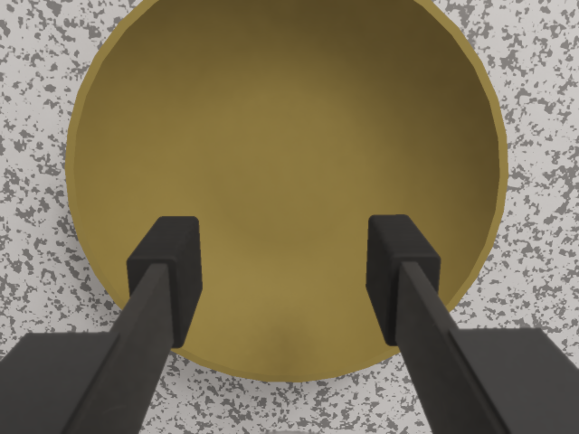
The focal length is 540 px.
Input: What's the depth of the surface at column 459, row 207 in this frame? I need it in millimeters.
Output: 202 millimetres
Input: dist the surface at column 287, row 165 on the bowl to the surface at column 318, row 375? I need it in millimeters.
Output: 84 millimetres
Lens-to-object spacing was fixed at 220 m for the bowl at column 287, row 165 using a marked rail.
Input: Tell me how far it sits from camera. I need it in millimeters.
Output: 220 m can't be right. It looks like about 218 millimetres.
